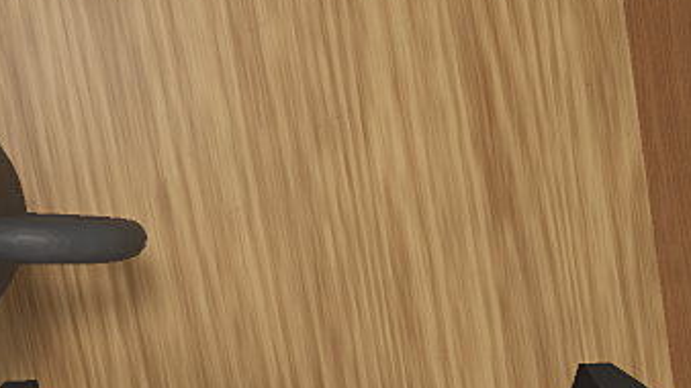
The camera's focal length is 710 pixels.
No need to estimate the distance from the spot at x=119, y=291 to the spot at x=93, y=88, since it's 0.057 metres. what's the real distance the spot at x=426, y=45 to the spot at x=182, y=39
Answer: 0.074 metres.
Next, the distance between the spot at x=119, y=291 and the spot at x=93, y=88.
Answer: 0.057 metres.
